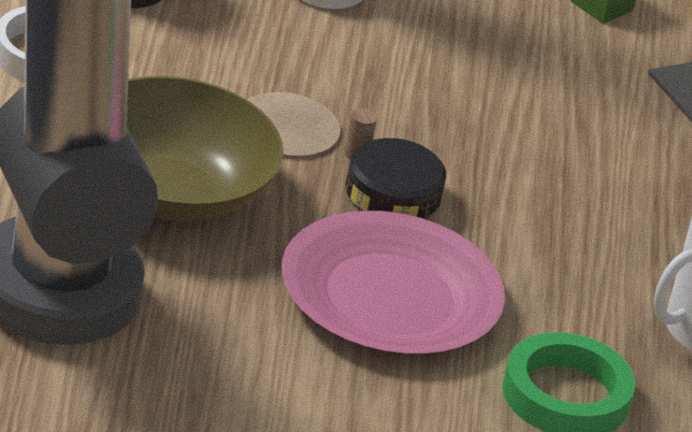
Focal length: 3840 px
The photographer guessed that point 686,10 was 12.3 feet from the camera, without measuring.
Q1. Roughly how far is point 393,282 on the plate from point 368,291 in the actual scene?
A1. I'd say 0.1 feet.

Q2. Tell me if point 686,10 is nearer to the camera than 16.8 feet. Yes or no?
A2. Yes

